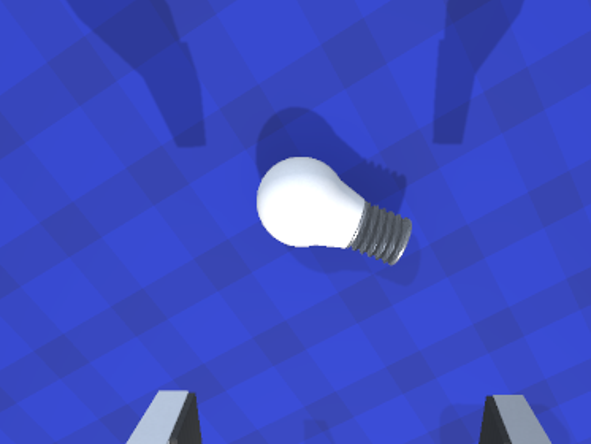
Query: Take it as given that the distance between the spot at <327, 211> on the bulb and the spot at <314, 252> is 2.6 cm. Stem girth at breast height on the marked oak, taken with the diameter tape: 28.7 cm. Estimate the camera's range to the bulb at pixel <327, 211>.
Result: The depth is 11.8 cm.
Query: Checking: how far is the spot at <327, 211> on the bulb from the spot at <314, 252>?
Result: It comes to 2.6 cm.
